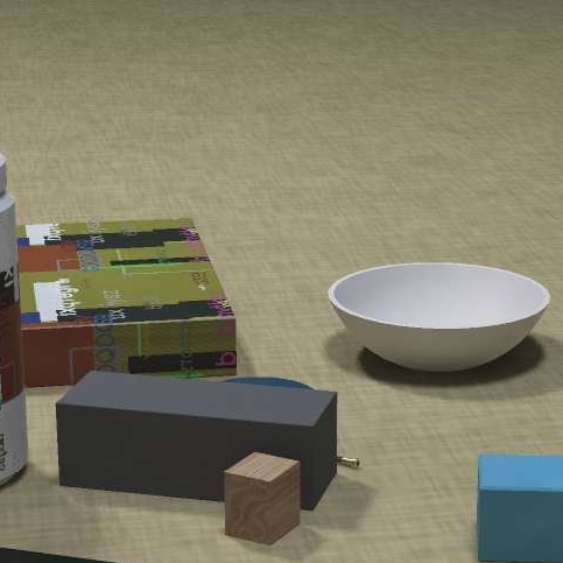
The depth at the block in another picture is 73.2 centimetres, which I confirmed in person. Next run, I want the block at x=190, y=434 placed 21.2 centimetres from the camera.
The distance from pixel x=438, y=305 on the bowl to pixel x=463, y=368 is 7.4 centimetres.
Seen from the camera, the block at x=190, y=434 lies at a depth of 85.5 centimetres.
